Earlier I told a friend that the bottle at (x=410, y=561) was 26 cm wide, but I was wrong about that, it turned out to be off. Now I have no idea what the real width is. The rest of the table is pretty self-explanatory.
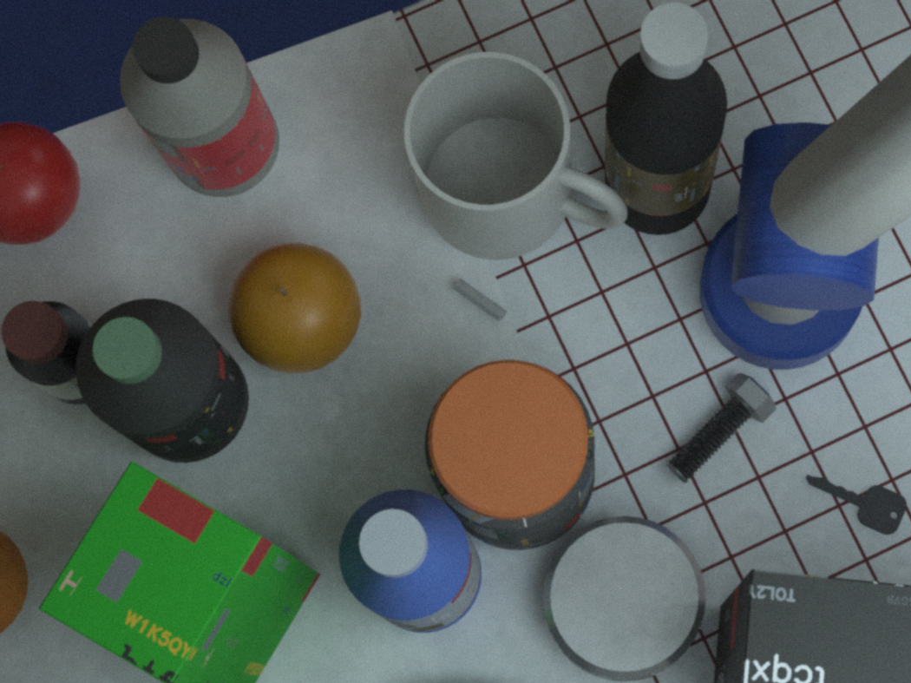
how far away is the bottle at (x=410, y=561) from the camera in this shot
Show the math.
True size ≈ 6.1 cm
Opposite edges: (378, 614), (446, 505)
Size in the image = sqrt((446 - 378)^2 + (614 - 505)^2) = 128 px
Focal length ≈ 1920 px
Depth = focal length * true size / size in the image = 1920 * 6.1 / 128 = 91.5 cm
